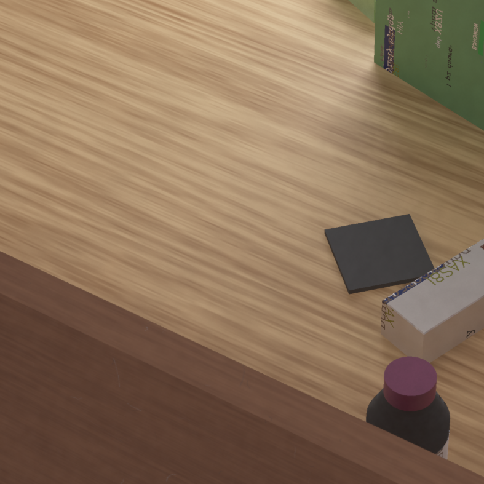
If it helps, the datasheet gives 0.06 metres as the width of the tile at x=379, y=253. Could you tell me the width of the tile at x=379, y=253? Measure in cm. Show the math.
Real size ≈ 6.0 cm (as stated)
So the width is 6.0 cm.
